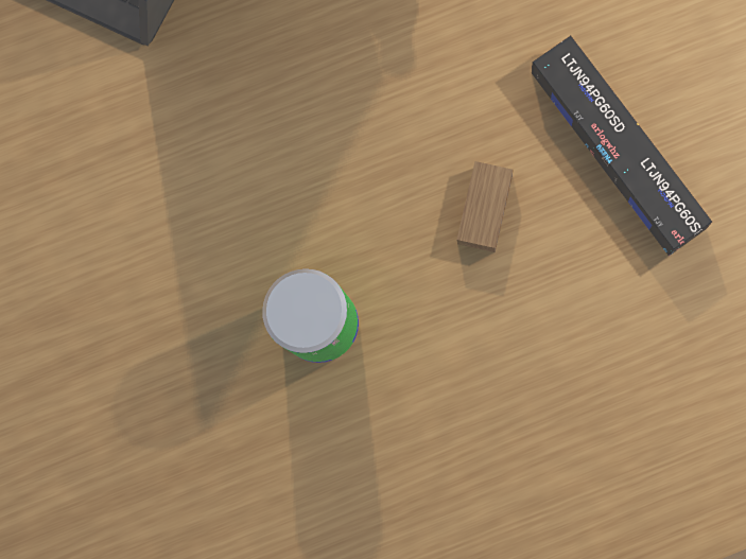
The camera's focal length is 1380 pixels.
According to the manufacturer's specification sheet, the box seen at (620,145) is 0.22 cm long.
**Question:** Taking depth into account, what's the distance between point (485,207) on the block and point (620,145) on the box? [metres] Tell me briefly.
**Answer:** About 0.14 m, straight-line.

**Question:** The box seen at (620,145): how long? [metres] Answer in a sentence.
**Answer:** I think there's been a mix-up: it looks like 0.22 m, not 0.22 cm.

